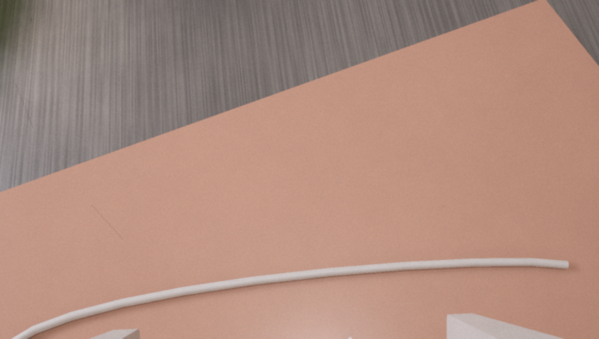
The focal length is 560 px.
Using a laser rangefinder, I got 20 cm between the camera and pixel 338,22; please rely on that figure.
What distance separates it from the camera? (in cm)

20

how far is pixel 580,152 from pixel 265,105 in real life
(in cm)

10

